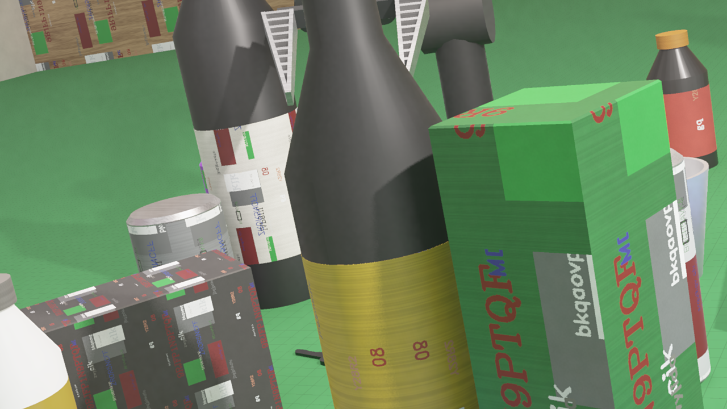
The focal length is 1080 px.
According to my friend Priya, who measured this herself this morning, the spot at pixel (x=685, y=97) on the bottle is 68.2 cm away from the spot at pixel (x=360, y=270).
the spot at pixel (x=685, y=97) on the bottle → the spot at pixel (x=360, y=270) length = 68.2 cm
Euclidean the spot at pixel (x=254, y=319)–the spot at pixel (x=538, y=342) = 29.5 cm
